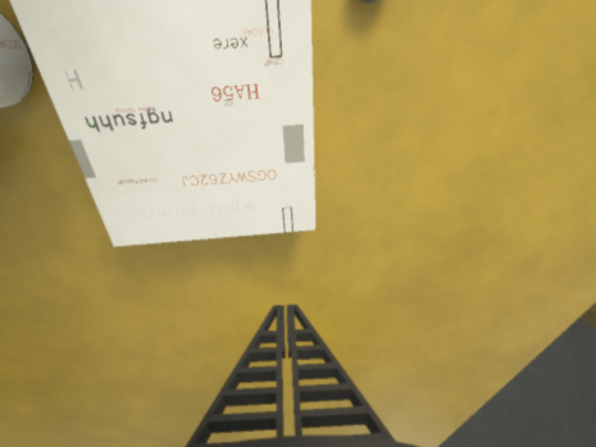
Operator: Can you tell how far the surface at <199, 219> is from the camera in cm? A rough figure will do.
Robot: 18 centimeters
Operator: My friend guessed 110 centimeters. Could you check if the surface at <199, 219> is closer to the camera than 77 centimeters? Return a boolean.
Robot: true
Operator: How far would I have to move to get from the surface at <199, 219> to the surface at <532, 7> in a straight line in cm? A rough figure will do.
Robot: 22 centimeters
